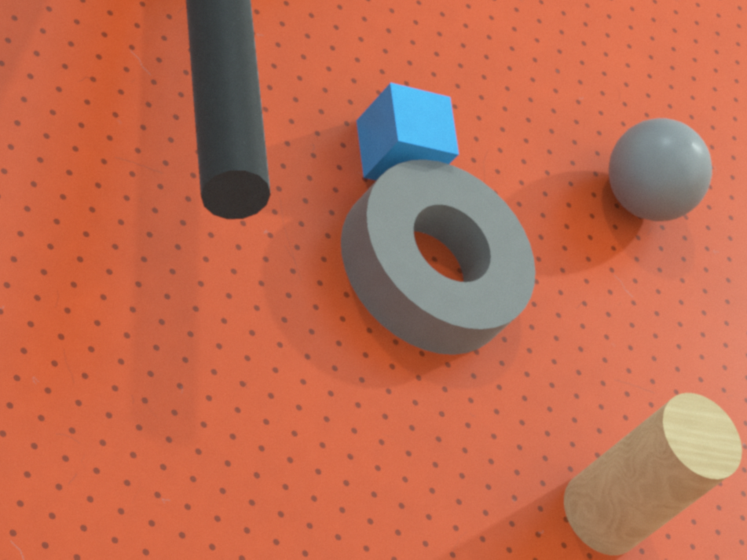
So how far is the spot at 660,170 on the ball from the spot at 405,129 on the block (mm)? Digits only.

108

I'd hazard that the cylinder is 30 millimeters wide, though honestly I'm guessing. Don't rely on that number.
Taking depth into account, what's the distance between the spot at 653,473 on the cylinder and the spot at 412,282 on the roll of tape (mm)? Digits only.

107

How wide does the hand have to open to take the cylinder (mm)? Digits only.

32

